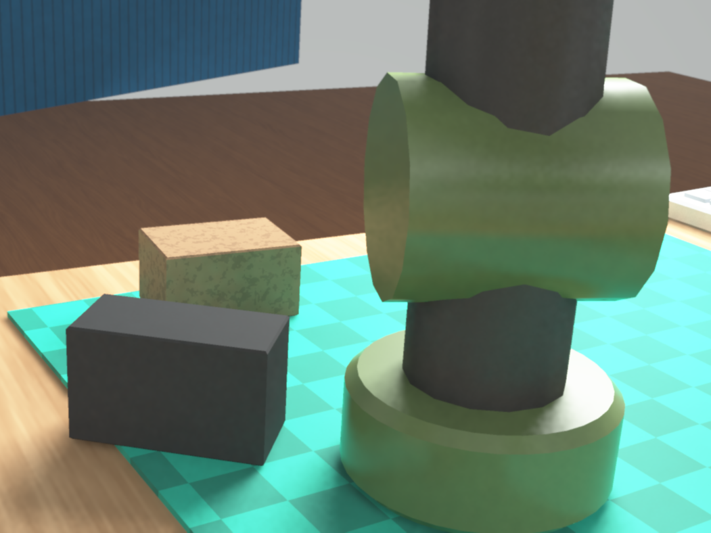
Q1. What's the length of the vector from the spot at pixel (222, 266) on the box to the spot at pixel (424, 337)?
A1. Around 5.8 inches.

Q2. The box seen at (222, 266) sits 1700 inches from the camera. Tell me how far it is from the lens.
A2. 1700 inches can't be right. It looks like about 18.3 inches.

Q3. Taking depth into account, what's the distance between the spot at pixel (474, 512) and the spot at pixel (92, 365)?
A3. Around 5.3 inches.

